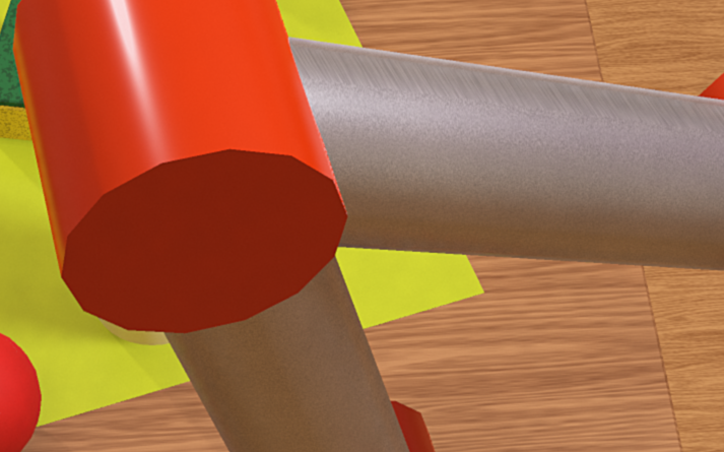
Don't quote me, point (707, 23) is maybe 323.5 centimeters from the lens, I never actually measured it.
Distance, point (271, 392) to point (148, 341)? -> The vector from point (271, 392) to point (148, 341) has a length of 47.1 centimeters.
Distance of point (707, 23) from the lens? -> The depth of point (707, 23) is 249.8 centimeters.
